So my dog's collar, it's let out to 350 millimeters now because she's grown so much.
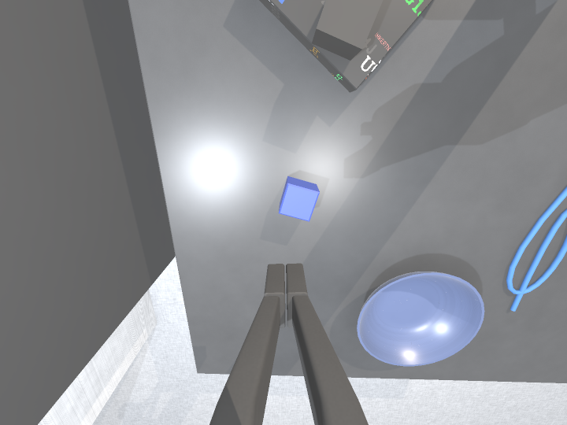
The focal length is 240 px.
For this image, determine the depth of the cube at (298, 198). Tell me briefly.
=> Relative to the camera, the cube at (298, 198) sits at a depth of 239 millimeters.
